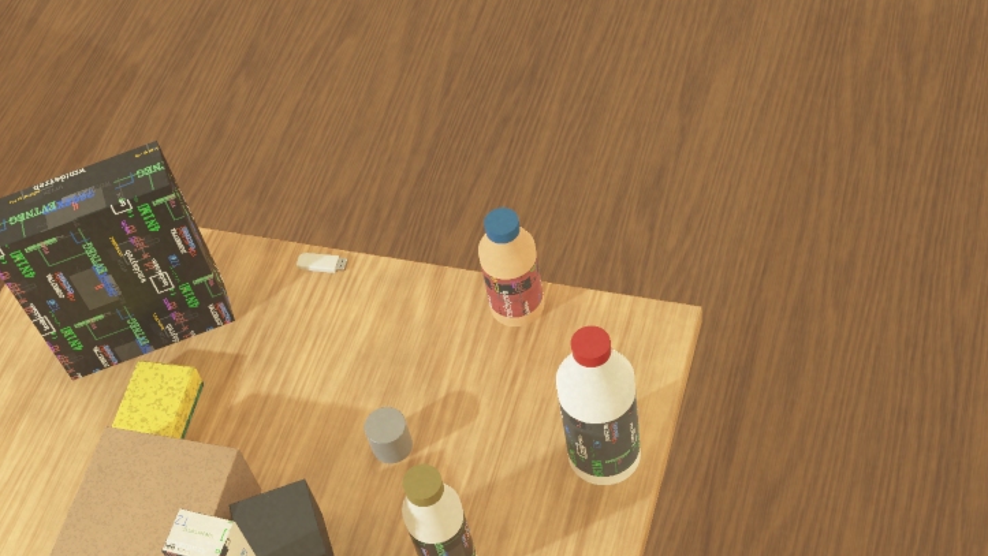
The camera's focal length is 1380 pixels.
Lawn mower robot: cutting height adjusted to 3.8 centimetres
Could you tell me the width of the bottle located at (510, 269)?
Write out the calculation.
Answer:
Distance from the camera ≈ 122.5 cm
Endpoints: (482, 271), (538, 262)
Size in pixels = √((538 − 482)² + (271 − 262)²) = 57 px
Actual size = distance from the camera × size in pixels / focal length = 122.5 × 57 / 1380 = 5.1 cm
